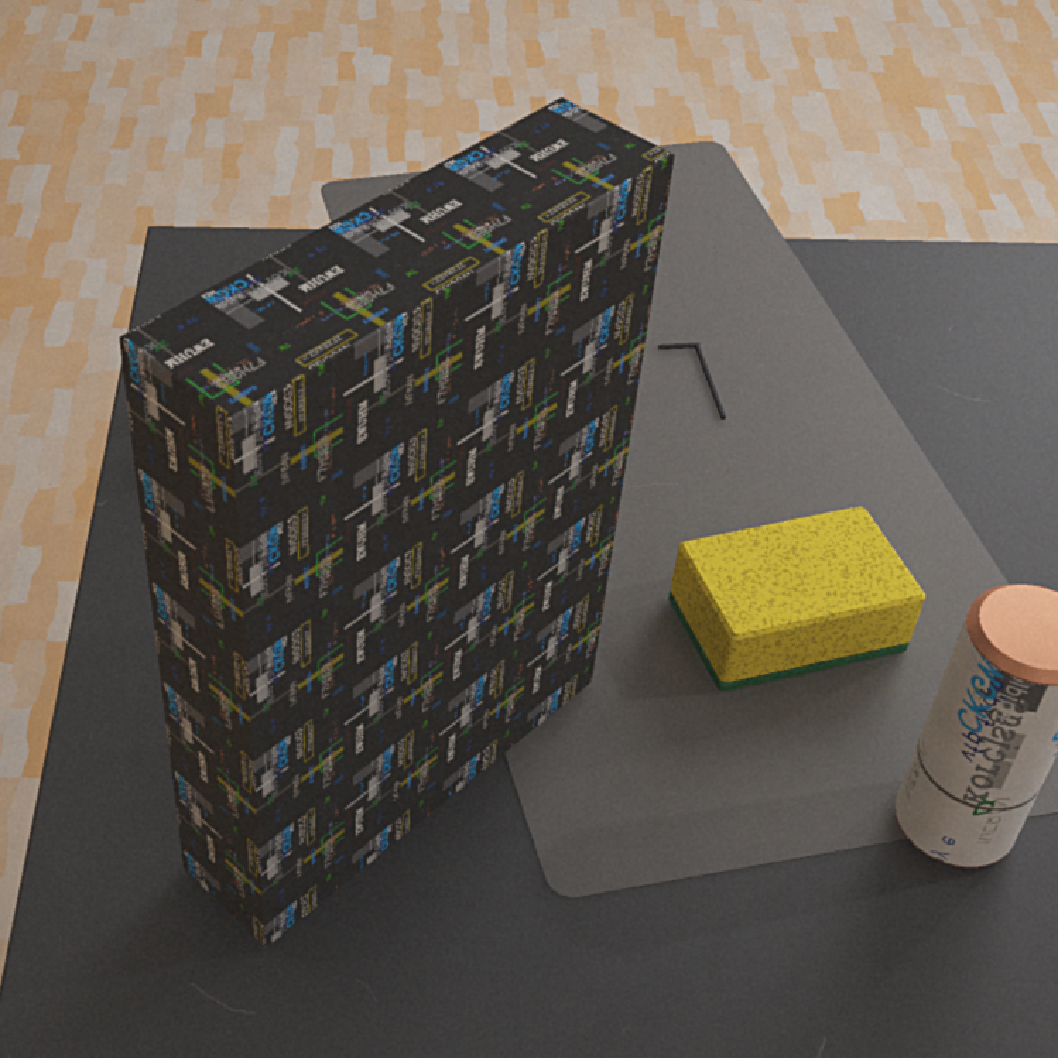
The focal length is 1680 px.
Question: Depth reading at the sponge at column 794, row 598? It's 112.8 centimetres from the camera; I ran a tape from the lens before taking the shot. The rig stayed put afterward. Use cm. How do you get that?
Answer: Distance from the camera ≈ 112.8 cm (your figure)
Answer: 112.8 cm
